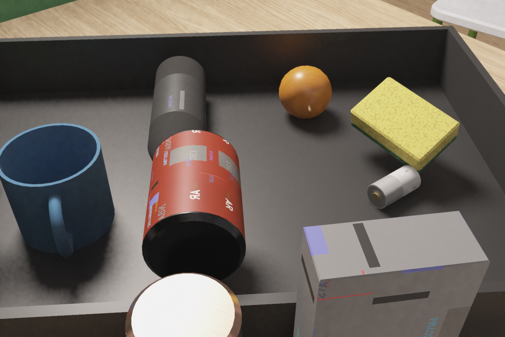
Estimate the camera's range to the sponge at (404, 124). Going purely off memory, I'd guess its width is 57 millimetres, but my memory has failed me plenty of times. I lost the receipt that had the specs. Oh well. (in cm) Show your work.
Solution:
Real span ≈ 6.5 cm
Edges: (384, 149), (422, 98)
Span in pixels = √((422 − 384)² + (149 − 98)²) = 64 px
Focal length ≈ 560 px
Depth = focal length × real span ÷ span in pixels = 560 × 6.5 ÷ 64 = 56.9 cm
